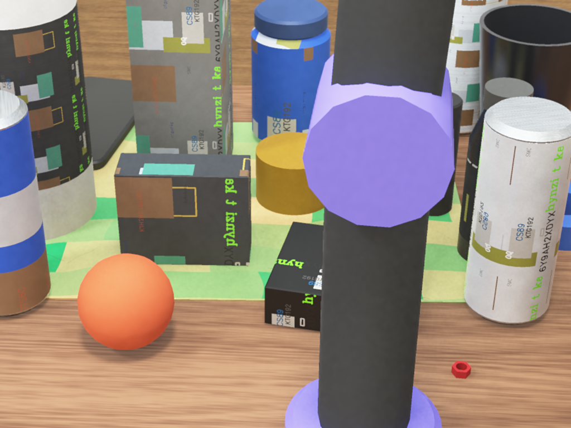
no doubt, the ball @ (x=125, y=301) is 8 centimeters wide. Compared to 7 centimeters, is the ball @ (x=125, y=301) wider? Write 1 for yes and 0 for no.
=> 1
